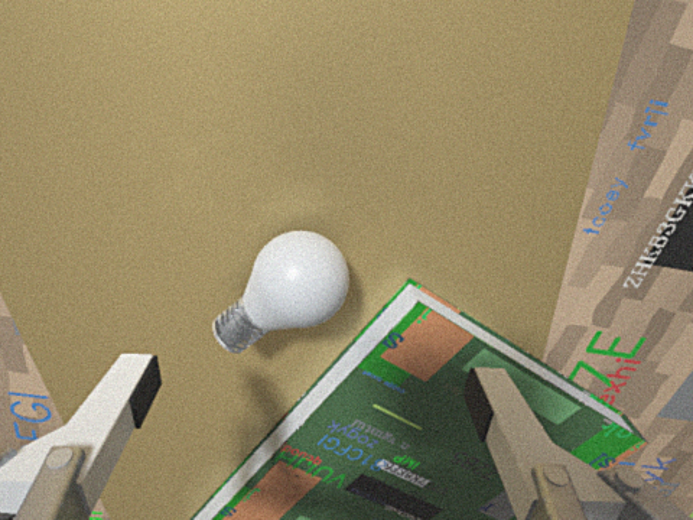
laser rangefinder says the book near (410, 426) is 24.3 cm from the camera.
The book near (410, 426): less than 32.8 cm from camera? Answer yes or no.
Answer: Yes
